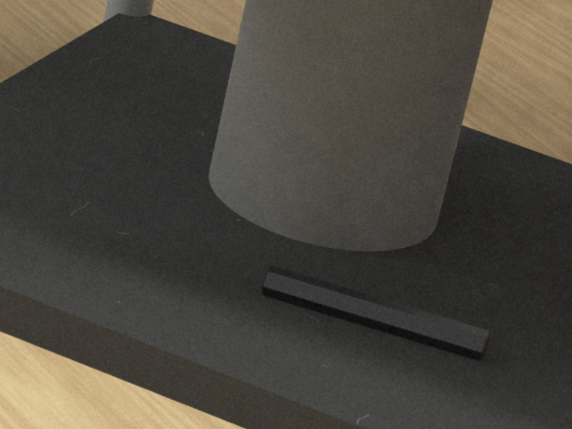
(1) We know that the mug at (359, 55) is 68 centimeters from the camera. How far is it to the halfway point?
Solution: Going by the figure you gave, it's 34 centimeters.
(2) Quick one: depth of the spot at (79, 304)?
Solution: 64.8 centimeters.
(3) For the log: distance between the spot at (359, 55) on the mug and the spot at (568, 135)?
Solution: It comes to 15.5 centimeters.
